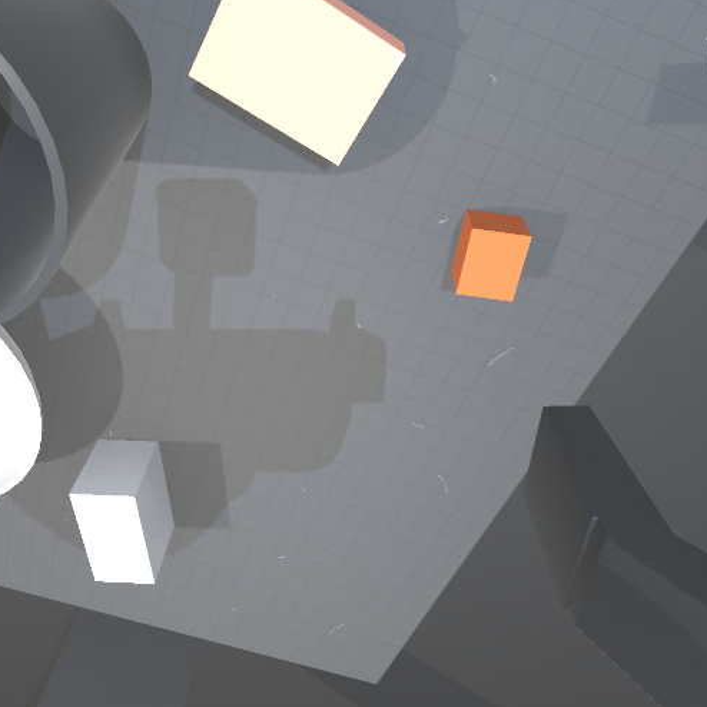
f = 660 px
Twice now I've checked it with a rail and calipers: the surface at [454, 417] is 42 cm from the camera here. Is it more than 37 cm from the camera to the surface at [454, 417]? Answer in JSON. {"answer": true}
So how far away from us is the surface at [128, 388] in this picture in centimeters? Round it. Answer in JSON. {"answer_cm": 42}
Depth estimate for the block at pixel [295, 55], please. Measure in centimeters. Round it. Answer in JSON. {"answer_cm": 27}
